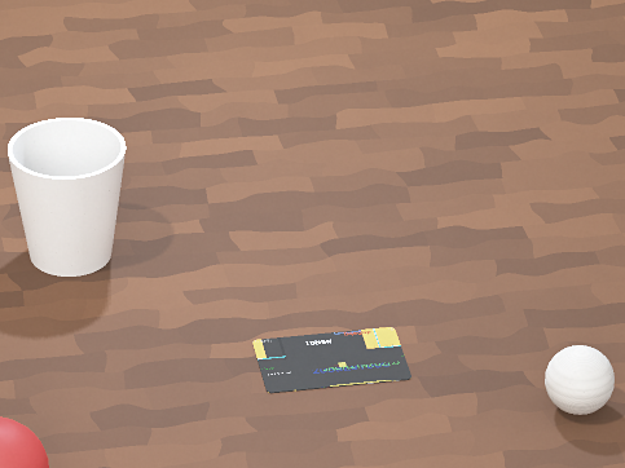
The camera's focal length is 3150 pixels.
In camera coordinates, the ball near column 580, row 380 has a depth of 6 feet.
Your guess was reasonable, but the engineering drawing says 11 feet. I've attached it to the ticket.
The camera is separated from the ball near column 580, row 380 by 11 feet.
